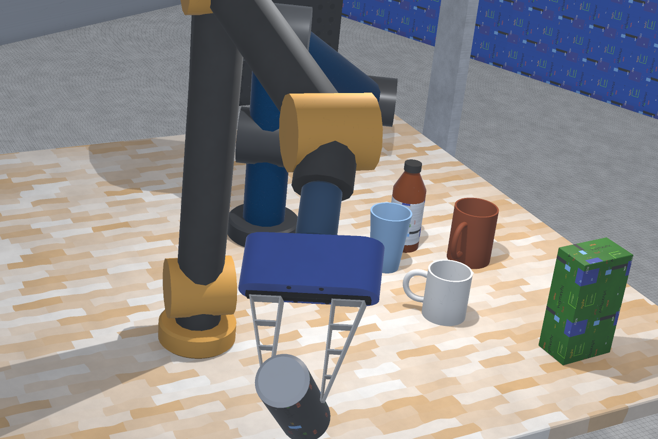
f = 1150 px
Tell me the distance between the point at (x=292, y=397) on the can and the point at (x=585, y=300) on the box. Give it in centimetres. about 74.7 cm
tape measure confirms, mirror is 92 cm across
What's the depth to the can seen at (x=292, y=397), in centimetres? about 107.3 cm
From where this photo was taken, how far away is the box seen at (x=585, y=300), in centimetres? about 169.3 cm
